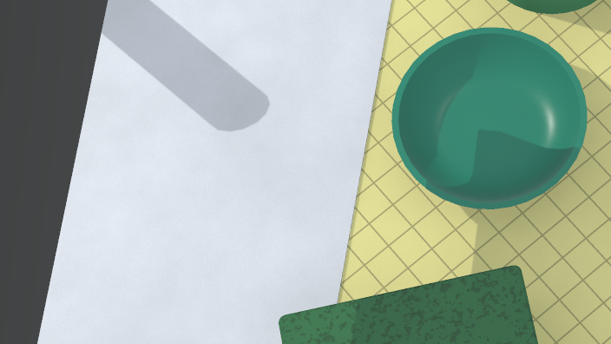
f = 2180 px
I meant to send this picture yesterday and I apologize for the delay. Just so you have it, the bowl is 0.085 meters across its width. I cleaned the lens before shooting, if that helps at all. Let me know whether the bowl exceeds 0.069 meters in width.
Yes.
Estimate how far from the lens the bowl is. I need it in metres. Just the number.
0.968
